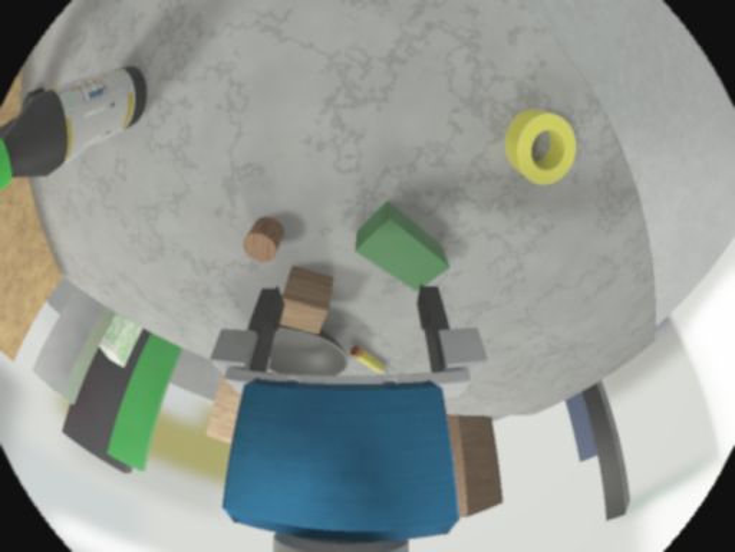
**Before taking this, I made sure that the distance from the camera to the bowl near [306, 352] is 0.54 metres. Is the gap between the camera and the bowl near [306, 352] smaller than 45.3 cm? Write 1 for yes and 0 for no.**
0

